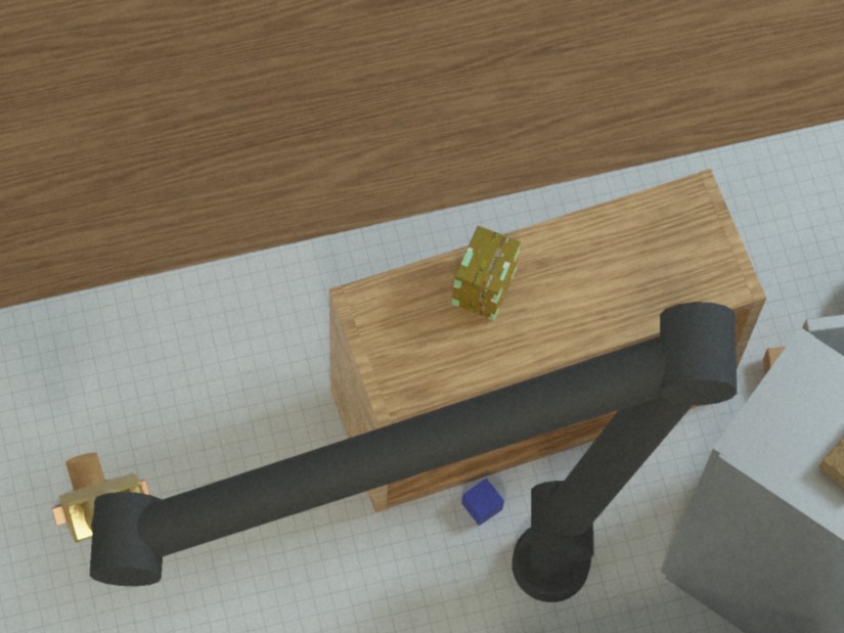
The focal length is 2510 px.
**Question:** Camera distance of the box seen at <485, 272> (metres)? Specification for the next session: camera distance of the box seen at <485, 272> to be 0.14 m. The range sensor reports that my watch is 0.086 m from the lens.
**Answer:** 2.58

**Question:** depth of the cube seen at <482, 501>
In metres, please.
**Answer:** 2.86

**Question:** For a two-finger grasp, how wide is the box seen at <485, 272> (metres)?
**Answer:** 0.05

